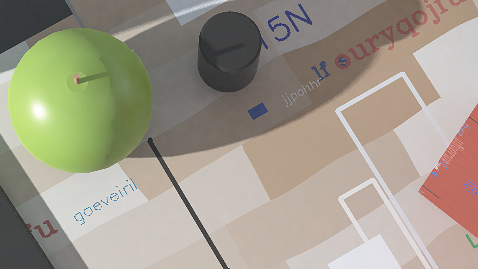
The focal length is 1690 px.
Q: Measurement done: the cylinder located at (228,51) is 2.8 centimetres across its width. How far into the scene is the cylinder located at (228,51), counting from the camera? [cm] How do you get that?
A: Actual span: about 2.8 cm, as given
Edge pixels: (198, 49), (259, 54)
Apparent span = sqrt((259 - 198)^2 + (54 - 49)^2) = 61 px
Distance from the camera = focal length * actual span / apparent span = 1690 * 2.8 / 61 = 77.6 cm
